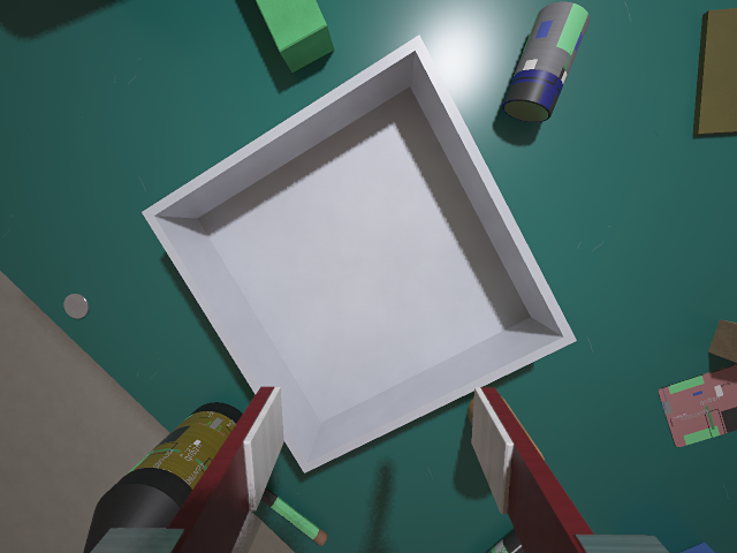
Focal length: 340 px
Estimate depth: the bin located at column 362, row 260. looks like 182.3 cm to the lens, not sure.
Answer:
26.7 cm.
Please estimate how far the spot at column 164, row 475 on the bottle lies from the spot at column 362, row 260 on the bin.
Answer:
19.2 cm.
